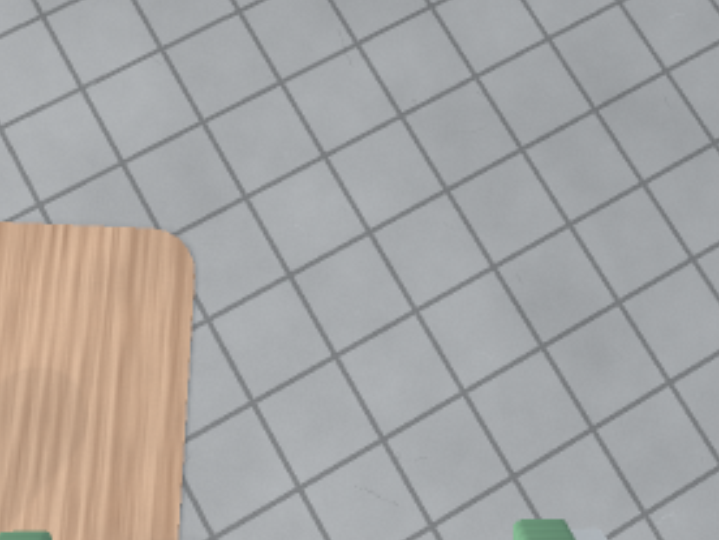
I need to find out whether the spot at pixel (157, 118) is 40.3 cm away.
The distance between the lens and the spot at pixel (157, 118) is 40.4 cm.
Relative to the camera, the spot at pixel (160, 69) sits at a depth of 40.9 cm.
